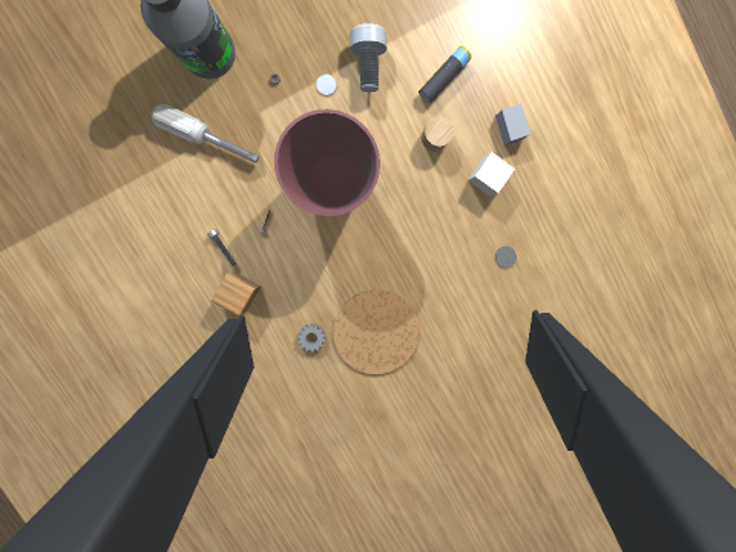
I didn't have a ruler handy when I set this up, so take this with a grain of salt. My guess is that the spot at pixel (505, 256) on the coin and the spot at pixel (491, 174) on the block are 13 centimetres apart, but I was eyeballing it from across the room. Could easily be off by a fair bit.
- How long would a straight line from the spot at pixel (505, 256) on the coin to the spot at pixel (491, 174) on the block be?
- 9.7 centimetres.
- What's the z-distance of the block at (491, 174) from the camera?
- 44.6 centimetres.
